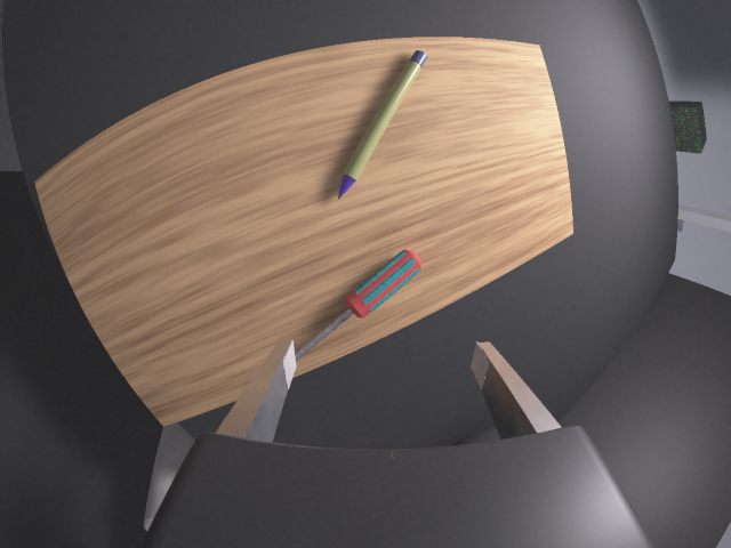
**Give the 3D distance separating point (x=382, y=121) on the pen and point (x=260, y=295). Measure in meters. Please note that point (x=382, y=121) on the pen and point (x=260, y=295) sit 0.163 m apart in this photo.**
0.163 m

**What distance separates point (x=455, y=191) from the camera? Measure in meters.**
0.256 m

